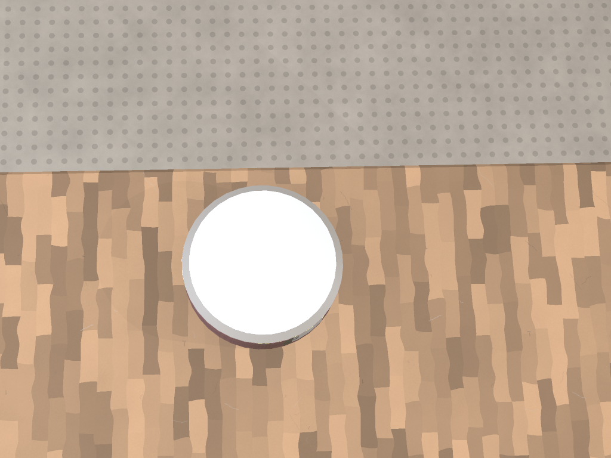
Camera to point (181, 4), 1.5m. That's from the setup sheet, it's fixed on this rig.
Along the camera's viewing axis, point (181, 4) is 1.5m out.
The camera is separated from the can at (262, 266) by 0.544m.
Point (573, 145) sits 1.488m from the camera.
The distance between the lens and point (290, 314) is 0.539m.
